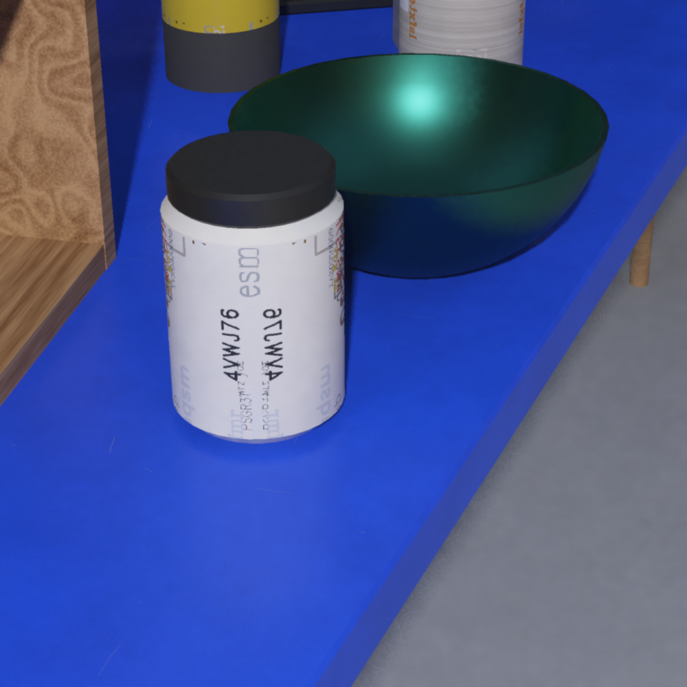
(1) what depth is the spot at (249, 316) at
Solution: ~693 mm
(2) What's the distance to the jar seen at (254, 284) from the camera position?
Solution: ~686 mm
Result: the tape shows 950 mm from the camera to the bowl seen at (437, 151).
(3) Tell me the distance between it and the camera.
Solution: 950 mm
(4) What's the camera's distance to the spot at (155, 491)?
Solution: ~699 mm
